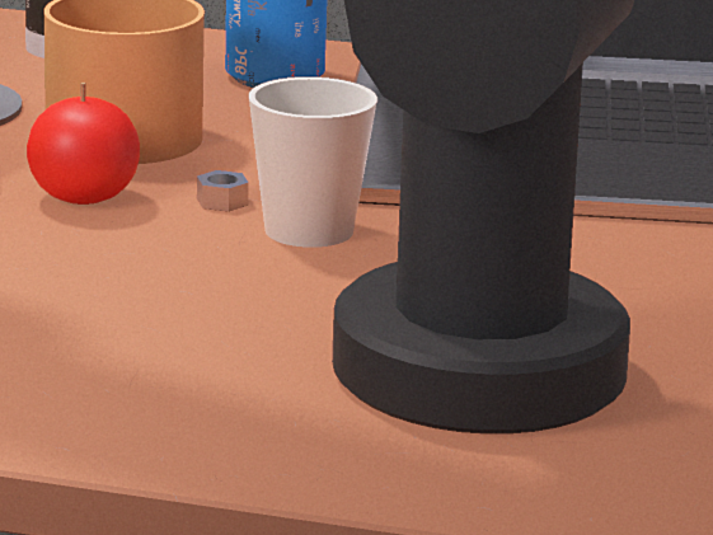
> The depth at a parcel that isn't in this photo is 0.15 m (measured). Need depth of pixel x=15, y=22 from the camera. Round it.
about 1.8 m
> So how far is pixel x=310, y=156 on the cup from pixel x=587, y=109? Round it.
about 0.3 m
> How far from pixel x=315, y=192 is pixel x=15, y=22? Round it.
about 0.4 m
